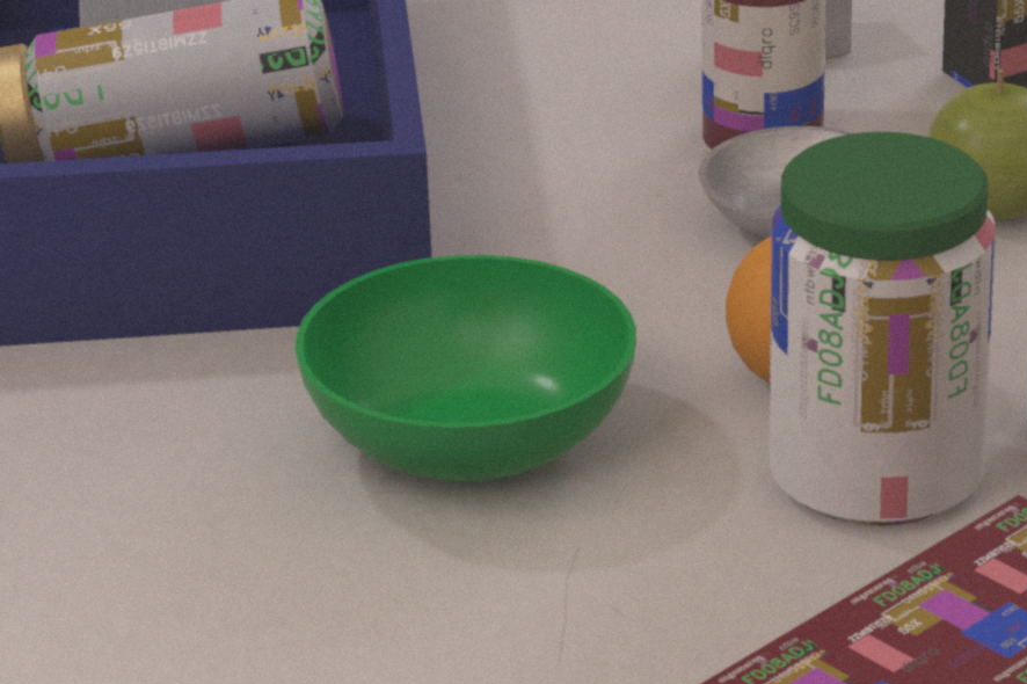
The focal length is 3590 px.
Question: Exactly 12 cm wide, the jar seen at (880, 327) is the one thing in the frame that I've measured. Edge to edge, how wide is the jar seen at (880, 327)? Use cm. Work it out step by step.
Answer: Real span = 12.0 cm (from the question)
Answer: 12.0 cm
